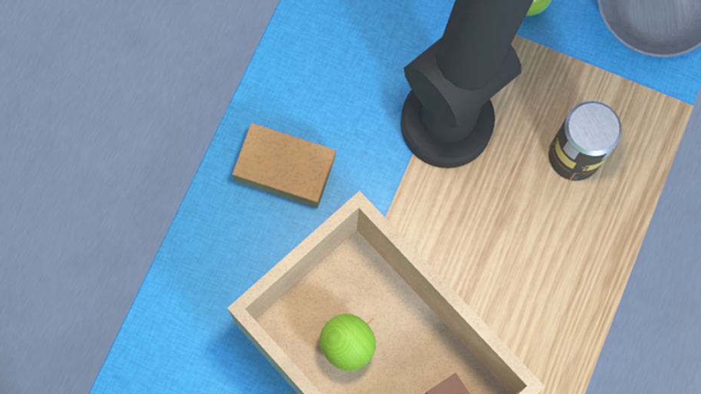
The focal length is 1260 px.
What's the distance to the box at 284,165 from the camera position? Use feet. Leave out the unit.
5
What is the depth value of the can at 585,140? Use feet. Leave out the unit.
4.8
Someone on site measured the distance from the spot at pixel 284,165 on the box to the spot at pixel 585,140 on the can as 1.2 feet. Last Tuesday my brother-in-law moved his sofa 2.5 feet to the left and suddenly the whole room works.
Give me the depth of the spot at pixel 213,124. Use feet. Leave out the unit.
8.1
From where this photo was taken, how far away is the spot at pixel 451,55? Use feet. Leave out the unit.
4.2
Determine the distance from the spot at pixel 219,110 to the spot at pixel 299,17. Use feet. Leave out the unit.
2.8
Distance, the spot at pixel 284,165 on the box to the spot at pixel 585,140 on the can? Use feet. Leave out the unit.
1.2
